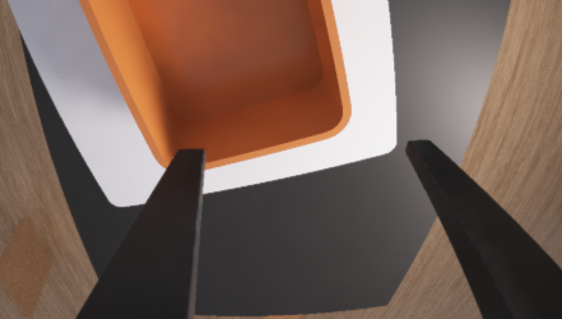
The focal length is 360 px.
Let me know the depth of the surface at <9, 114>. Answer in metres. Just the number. 1.339
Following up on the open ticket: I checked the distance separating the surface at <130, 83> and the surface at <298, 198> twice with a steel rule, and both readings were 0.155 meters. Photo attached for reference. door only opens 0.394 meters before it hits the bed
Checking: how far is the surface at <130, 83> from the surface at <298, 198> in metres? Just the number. 0.155
